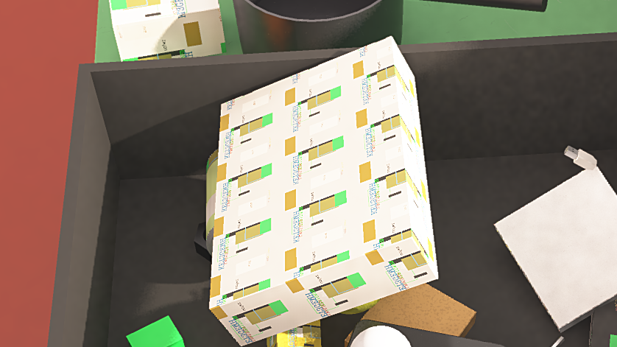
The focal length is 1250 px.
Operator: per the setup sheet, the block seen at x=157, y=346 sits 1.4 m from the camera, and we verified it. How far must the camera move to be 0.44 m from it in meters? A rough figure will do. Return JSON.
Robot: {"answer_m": 0.96}
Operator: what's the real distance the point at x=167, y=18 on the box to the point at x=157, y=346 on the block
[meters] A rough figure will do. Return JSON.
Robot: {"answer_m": 0.49}
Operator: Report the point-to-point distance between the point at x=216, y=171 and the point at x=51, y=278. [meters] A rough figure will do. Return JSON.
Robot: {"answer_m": 1.24}
